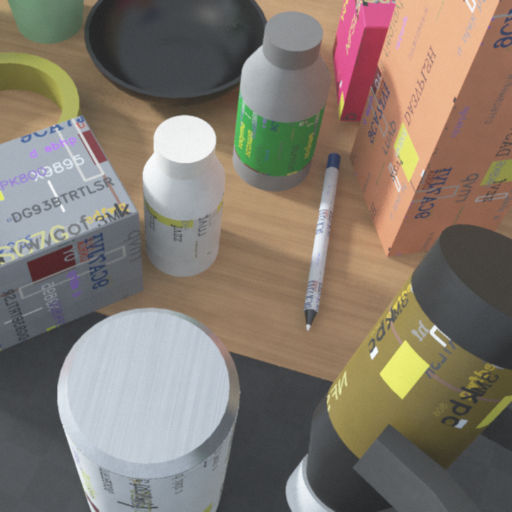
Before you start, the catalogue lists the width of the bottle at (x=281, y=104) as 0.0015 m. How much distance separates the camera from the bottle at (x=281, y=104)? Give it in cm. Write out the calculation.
0.0015 m can't be right, so I'll go by the picture.
Physical size ≈ 4.7 cm
Opposite edges: (240, 92), (324, 110)
Apparent size = √((324 − 240)² + (110 − 92)²) = 86 px
Focal length ≈ 780 px
Depth = focal length × physical size ÷ apparent size = 780 × 4.7 ÷ 86 = 42.6 cm
